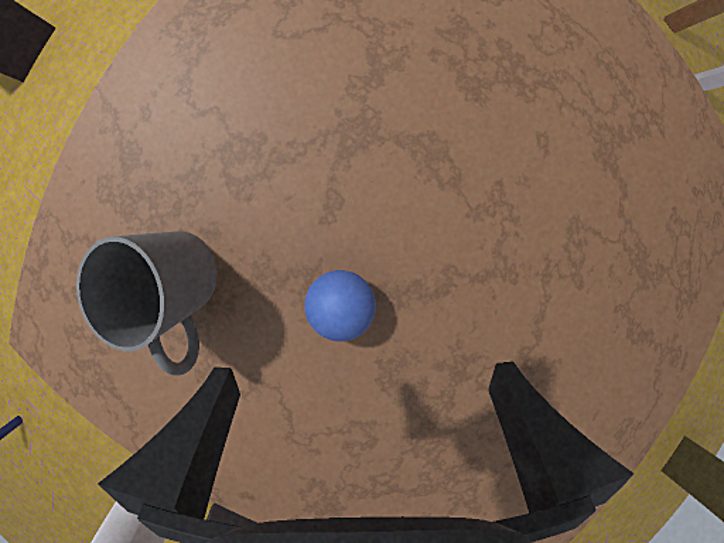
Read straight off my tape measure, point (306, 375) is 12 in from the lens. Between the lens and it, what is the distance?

12 in

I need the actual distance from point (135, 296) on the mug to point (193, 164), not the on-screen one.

Approx. 5 in

